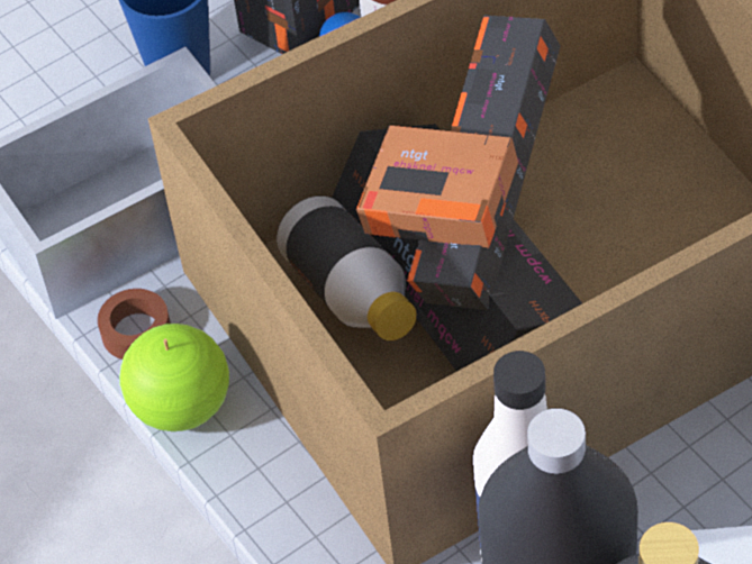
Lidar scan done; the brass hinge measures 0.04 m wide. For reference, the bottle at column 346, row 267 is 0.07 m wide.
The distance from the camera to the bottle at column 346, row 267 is 2.05 m.
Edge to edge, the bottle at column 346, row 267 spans 0.07 m.
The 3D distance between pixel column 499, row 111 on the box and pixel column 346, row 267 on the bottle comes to 0.19 m.
